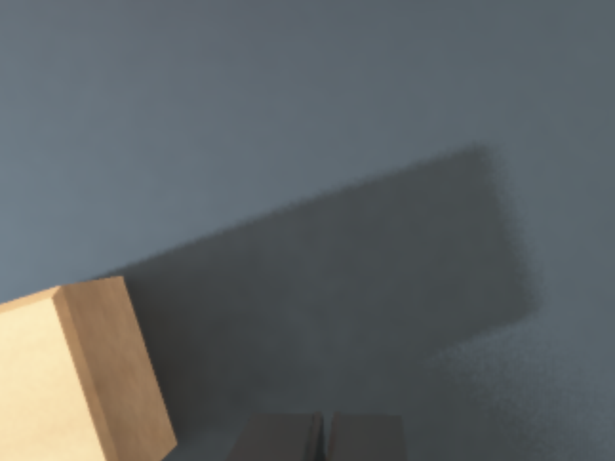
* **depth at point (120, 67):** 0.132 meters
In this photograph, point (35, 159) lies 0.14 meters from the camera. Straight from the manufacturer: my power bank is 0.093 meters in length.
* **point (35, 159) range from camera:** 0.14 meters
